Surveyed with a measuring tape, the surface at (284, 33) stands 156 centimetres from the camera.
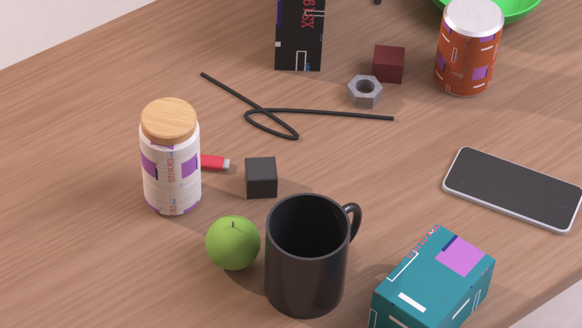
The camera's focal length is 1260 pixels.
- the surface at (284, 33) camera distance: 156 centimetres
